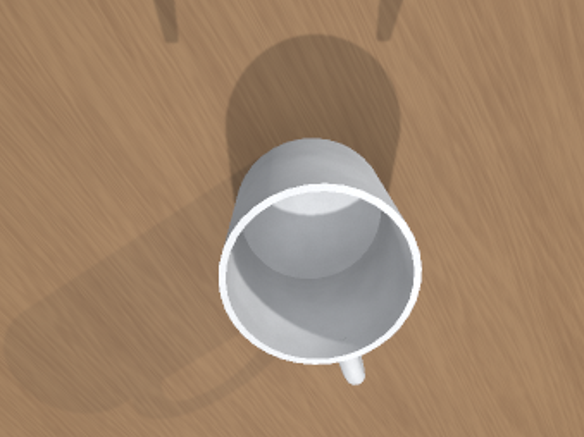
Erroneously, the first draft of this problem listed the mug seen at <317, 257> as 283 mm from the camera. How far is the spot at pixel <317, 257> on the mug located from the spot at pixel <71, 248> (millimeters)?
145 mm

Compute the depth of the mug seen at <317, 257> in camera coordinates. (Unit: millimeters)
291 mm

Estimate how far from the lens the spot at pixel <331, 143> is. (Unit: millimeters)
265 mm

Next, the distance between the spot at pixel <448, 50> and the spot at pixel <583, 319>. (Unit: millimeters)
187 mm

